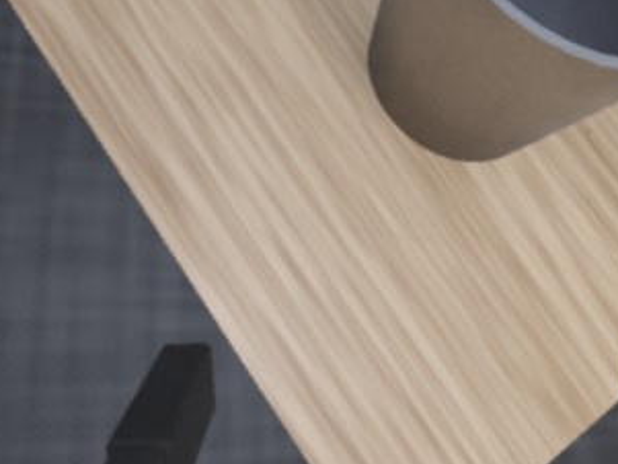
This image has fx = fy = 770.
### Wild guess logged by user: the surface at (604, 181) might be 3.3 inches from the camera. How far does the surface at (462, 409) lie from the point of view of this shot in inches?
8.5 inches.

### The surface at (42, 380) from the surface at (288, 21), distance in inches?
5.1 inches.

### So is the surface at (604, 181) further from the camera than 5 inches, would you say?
Yes.

